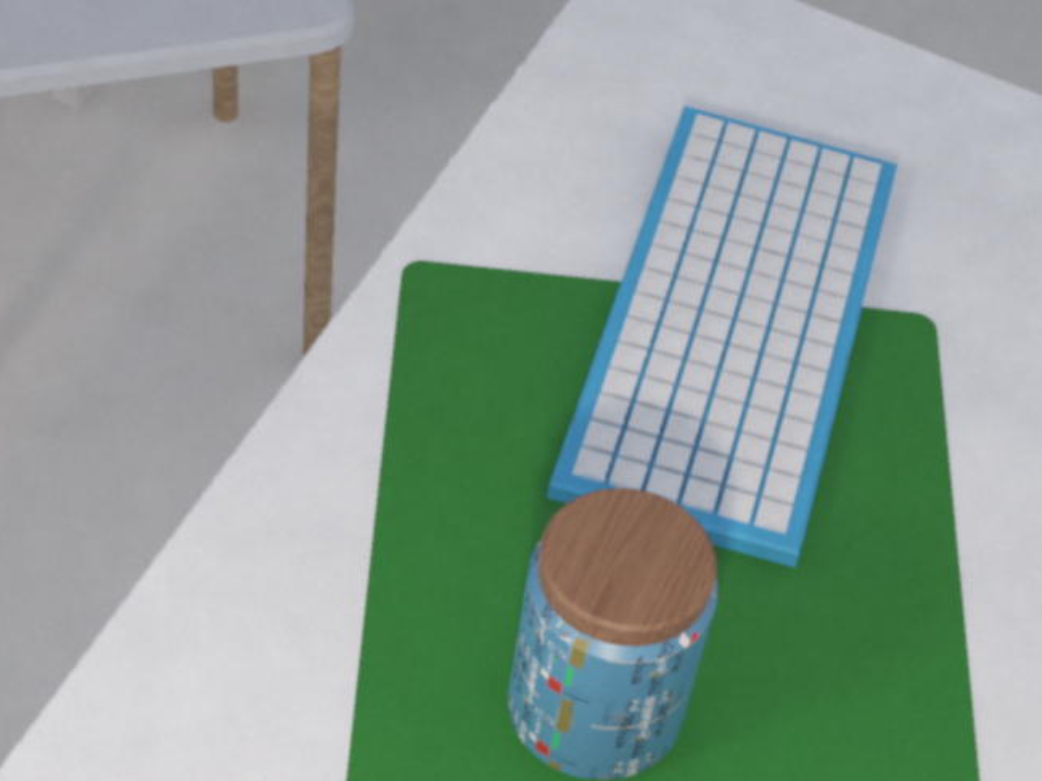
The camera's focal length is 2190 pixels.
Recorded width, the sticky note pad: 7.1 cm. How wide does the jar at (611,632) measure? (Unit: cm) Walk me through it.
Distance from the camera ~ 94.5 cm
Endpoints: (522, 619), (702, 649)
Size in the image = sqrt((702 - 522)**2 + (649 - 619)**2) = 182 px
Physical size = distance from the camera * size in the image / focal length = 94.5 * 182 / 2190 = 7.9 cm
